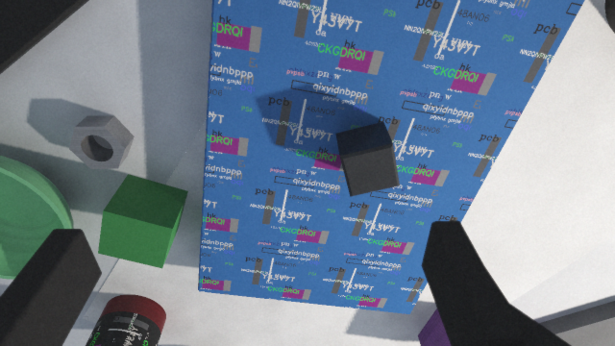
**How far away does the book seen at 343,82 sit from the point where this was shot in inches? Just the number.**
6.8

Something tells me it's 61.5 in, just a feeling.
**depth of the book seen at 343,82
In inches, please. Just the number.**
6.8

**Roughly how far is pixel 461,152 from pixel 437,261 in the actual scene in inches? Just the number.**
4.8

